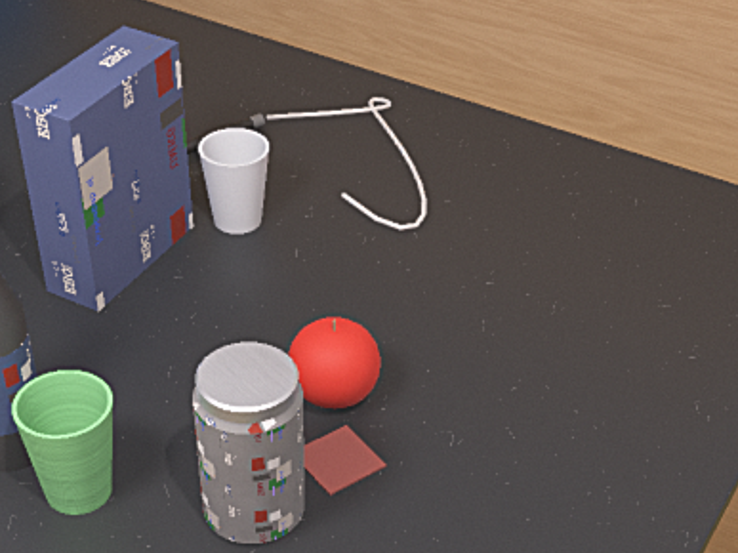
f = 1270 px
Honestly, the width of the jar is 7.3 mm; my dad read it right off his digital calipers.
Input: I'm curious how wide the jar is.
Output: That 7.3 mm doesn't fit this picture. I'd estimate 7.3 centimeters.
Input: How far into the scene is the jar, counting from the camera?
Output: 86.5 centimeters.
